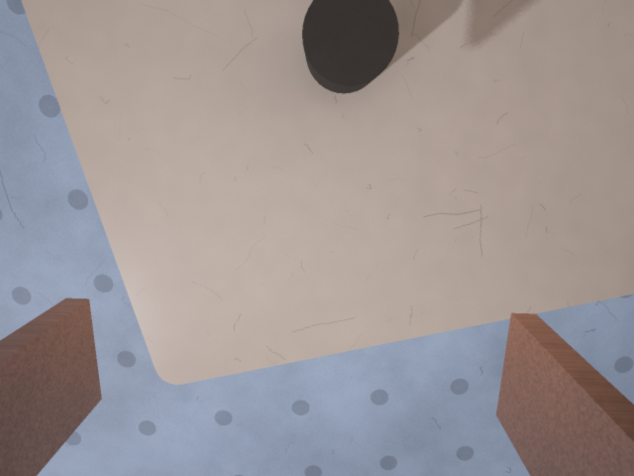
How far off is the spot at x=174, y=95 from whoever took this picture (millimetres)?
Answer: 207 mm.
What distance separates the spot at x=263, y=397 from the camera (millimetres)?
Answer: 251 mm.
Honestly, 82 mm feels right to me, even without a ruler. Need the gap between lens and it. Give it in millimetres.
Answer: 251 mm.
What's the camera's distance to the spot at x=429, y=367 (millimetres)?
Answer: 245 mm.
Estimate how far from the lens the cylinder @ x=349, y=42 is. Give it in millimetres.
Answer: 162 mm.
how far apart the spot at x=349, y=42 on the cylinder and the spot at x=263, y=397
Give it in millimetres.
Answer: 195 mm.
